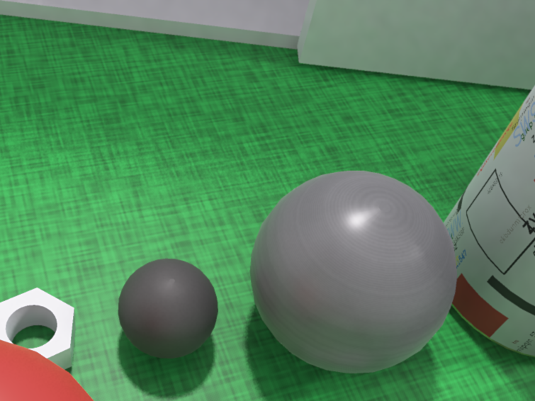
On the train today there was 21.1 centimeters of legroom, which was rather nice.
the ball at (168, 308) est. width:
3.2 centimeters
